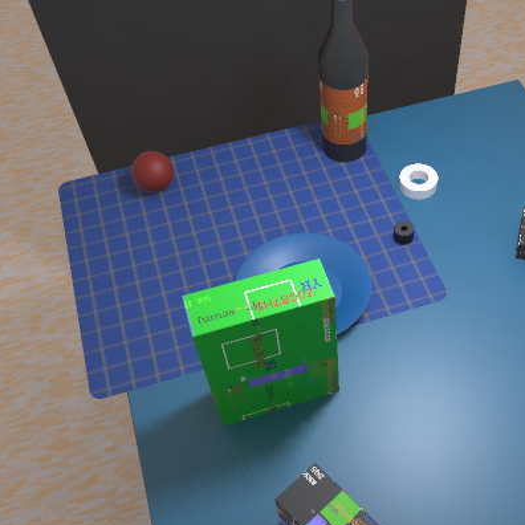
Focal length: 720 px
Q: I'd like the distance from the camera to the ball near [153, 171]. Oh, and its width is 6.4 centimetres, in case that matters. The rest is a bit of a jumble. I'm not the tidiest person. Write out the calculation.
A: Actual span ≈ 6.4 cm (given)
Opposite edges: (131, 171), (173, 171)
Span in pixels = 173 - 131 = 42 px
Depth = focal length · actual span / span in pixels = 720 · 6.4 / 42 = 109.7 cm
